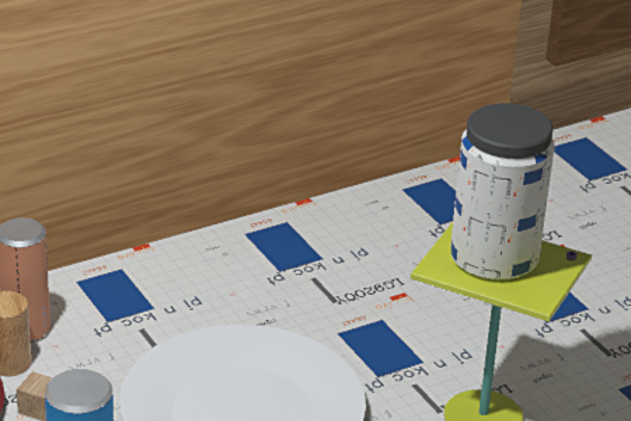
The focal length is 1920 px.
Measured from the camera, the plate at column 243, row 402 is 2.02 metres away.
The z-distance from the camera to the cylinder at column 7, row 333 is 2.02 metres.
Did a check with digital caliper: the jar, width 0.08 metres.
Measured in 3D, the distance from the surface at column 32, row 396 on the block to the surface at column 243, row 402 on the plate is 0.21 metres.
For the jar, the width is 0.08 metres.
